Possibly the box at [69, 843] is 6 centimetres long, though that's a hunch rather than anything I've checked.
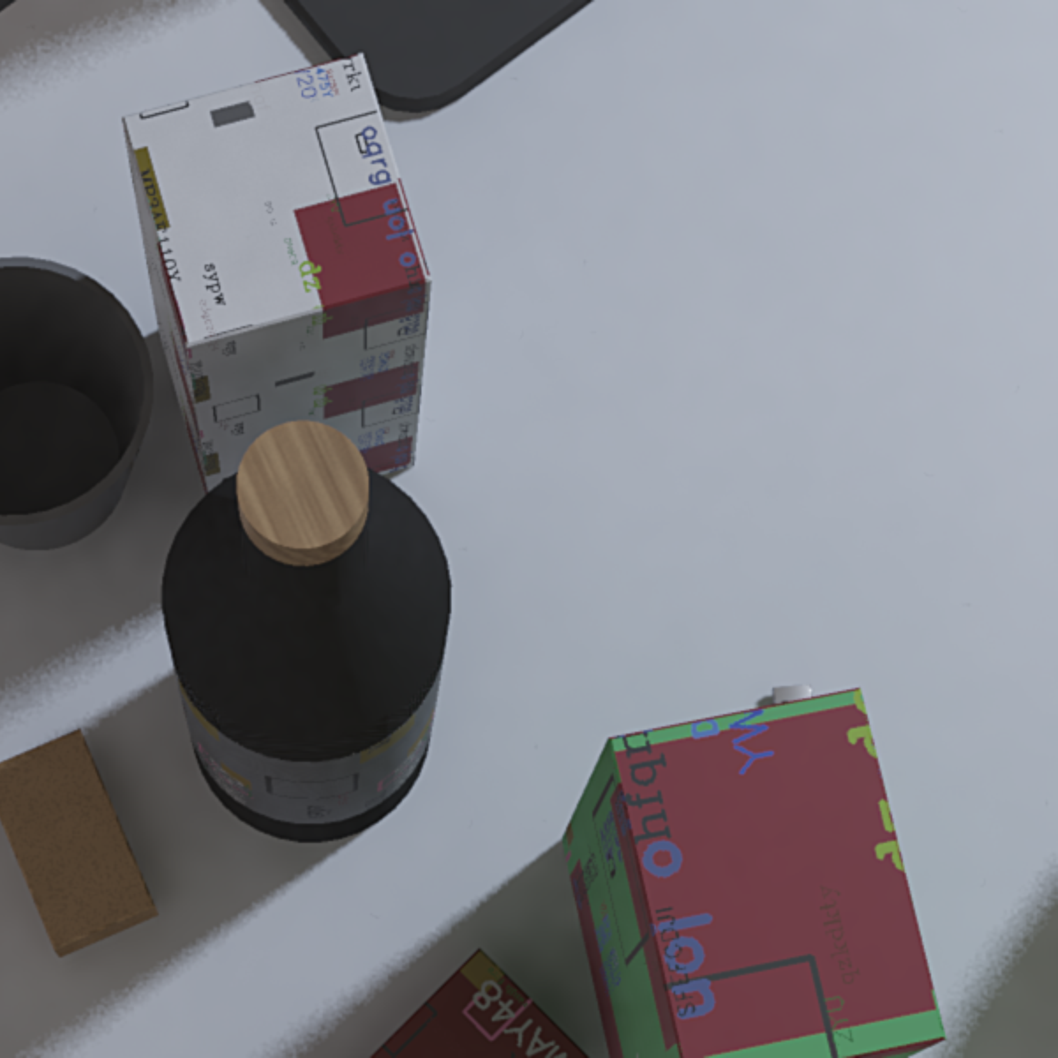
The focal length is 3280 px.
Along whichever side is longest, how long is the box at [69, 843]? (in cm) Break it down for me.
Distance from the camera ~ 100.4 cm
Edge pixels: (29, 749), (107, 934)
Size in pixels = sqrt((107 - 29)**2 + (934 - 749)**2) = 201 px
Physical size = distance from the camera * size in pixels / focal length = 100.4 * 201 / 3280 = 6.2 cm
